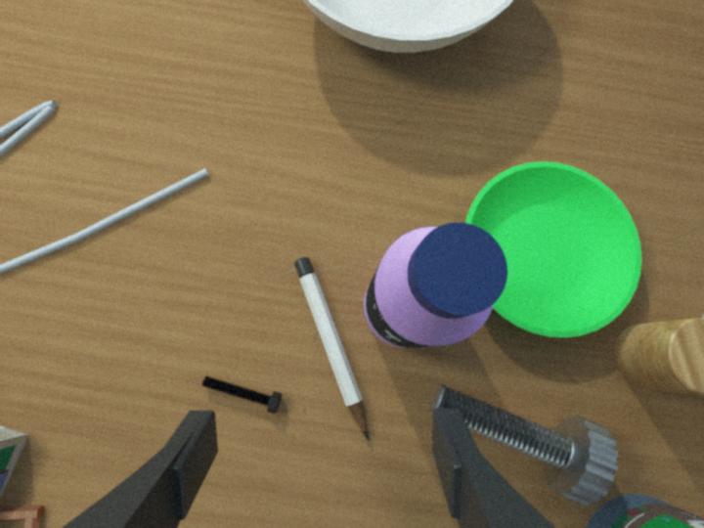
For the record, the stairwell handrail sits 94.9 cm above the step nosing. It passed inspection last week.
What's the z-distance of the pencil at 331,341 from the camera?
22.7 cm
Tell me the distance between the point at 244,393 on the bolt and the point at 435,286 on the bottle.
13.1 cm
